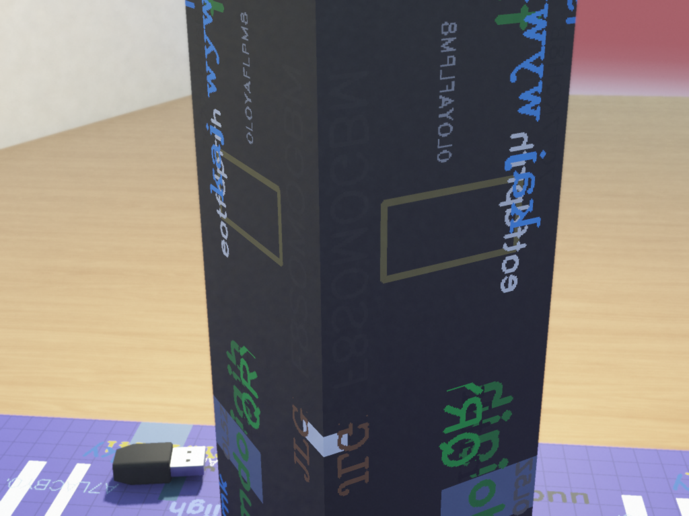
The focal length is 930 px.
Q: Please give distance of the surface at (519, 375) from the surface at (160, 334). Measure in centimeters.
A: 209.5 cm.
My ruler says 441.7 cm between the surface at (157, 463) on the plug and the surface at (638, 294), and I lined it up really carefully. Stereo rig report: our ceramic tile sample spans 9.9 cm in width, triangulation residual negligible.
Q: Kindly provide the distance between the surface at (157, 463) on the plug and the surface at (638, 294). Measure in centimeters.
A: 441.7 cm.
